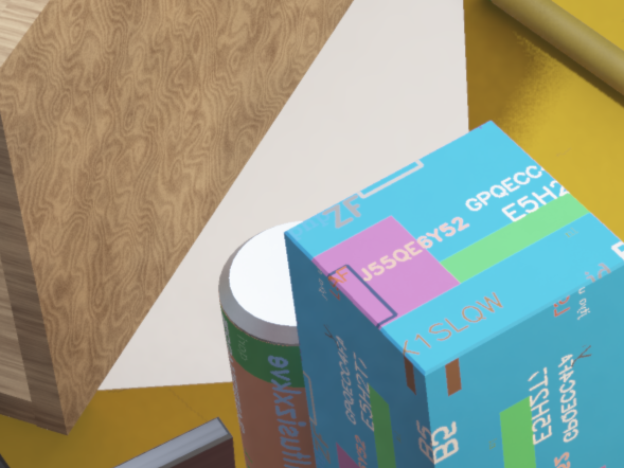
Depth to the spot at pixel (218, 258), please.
Around 1.4 m.
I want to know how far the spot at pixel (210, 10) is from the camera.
Around 1.37 m.
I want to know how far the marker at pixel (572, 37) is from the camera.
Around 1.45 m.
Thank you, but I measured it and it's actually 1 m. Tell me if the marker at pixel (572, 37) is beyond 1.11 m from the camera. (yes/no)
No.
